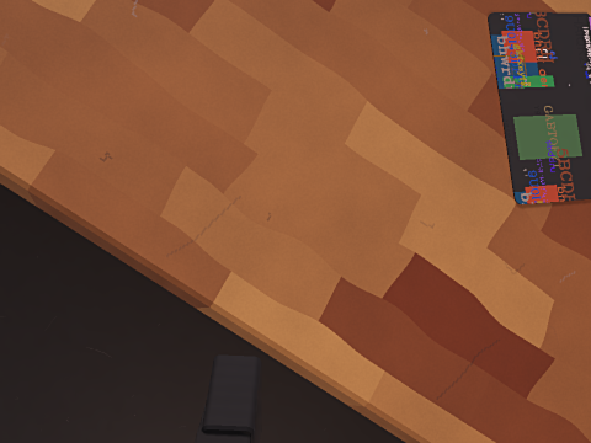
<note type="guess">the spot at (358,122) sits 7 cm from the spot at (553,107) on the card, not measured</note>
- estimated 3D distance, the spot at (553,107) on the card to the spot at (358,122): 9.3 cm.
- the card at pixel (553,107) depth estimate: 35 cm.
